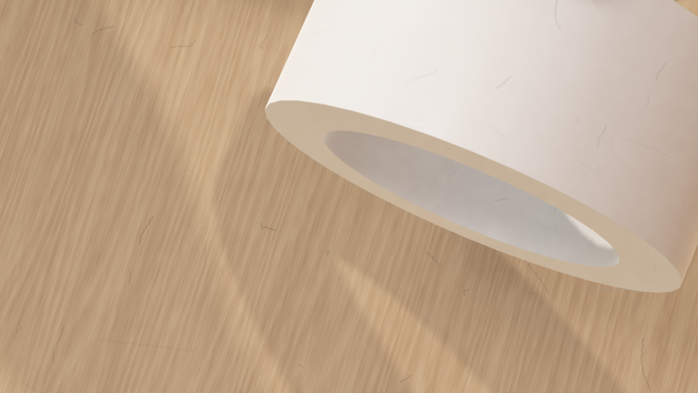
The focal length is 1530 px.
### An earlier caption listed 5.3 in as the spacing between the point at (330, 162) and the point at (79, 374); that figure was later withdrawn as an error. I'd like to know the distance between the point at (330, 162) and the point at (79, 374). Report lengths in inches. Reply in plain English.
Just about 6 in.

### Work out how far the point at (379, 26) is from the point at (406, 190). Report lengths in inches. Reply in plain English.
3.2 in

